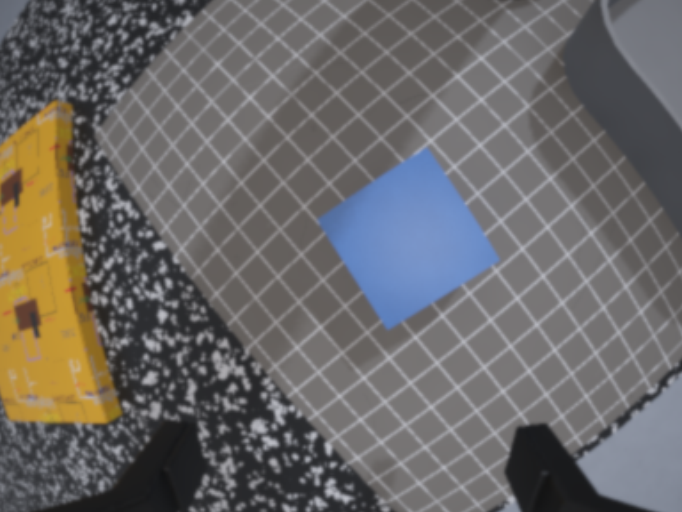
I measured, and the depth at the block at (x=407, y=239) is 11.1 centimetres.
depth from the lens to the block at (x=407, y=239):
11.1 centimetres
